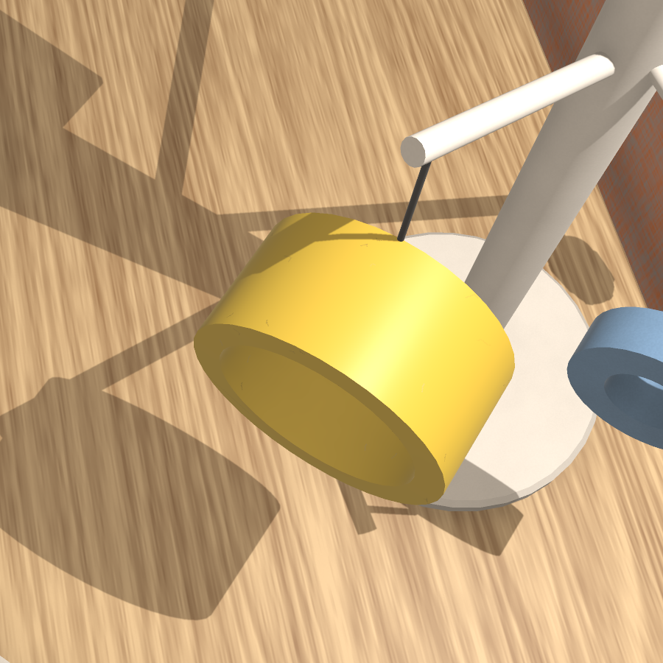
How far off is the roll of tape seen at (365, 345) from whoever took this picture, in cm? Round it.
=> Its depth is about 31 centimeters.
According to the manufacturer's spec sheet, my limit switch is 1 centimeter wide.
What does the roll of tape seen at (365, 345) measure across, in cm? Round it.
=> 9 centimeters or so.
